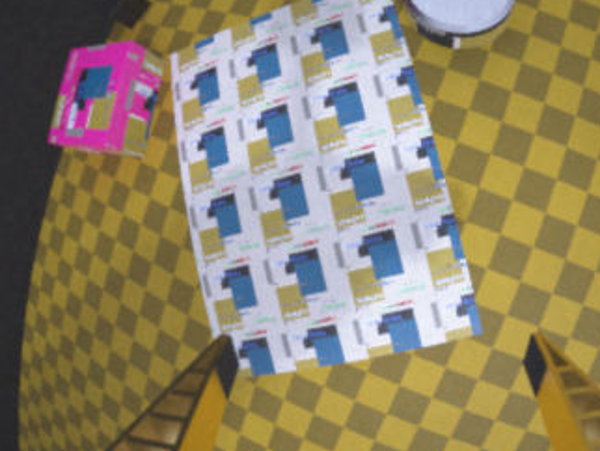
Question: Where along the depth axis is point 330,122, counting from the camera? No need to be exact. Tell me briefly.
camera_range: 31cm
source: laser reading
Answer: 31cm.

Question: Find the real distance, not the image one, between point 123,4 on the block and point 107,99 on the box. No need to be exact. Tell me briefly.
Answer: 12cm

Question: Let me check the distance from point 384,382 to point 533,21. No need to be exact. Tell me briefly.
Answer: 30cm

